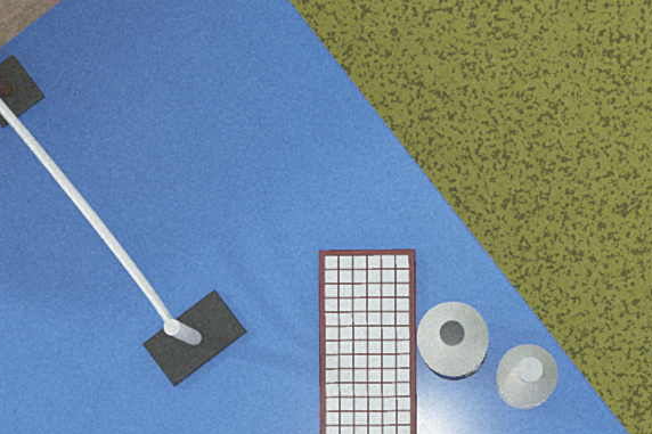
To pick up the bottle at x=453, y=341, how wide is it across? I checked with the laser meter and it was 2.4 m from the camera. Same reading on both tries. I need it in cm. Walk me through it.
Distance from the camera ≈ 240.0 cm (your figure)
Edge pixels: (417, 341), (487, 341)
Size in pixels = 487 − 417 = 70 px
Focal length ≈ 1980 px
True size = distance from the camera × size in pixels ÷ focal length = 240.0 × 70 ÷ 1980 = 8.5 cm
